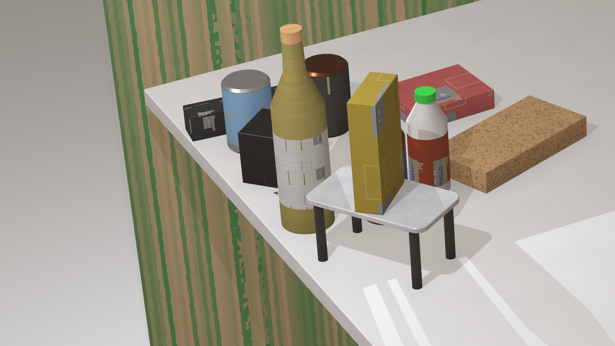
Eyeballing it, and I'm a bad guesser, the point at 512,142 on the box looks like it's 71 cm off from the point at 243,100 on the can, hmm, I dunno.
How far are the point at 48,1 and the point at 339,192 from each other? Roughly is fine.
Approx. 323 cm

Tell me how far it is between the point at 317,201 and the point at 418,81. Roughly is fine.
Approx. 50 cm

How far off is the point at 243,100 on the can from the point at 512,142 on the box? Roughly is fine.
Approx. 40 cm

